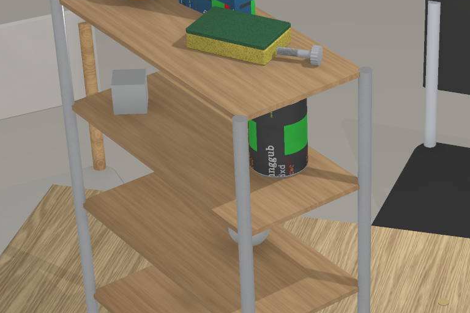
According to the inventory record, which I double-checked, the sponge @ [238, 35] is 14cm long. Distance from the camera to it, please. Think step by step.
Real size = 14.0 cm, as given
Edges: (190, 25), (285, 45)
Size in pixels = sqrt((285 - 190)**2 + (45 - 25)**2) = 97 px
Focal length ~ 1530 px
Depth = focal length * real size / size in pixels = 1530 * 14.0 / 97 = 220.8 cm
